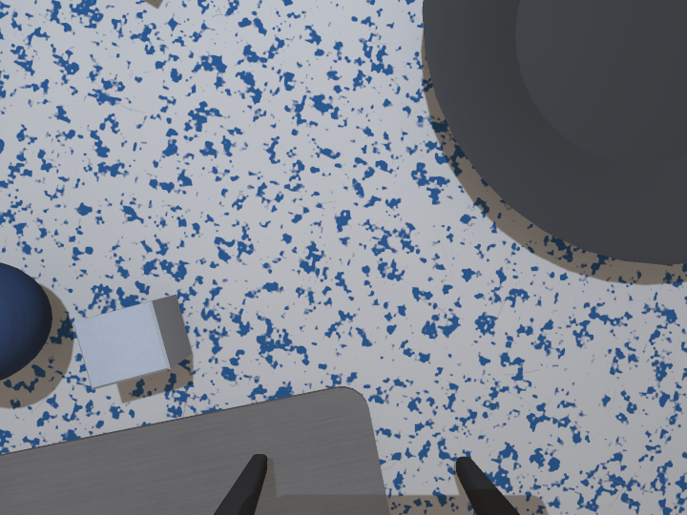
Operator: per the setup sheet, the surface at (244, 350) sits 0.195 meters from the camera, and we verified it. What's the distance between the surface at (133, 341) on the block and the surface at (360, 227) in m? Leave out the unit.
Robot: 0.108
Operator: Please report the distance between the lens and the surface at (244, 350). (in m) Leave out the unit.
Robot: 0.195
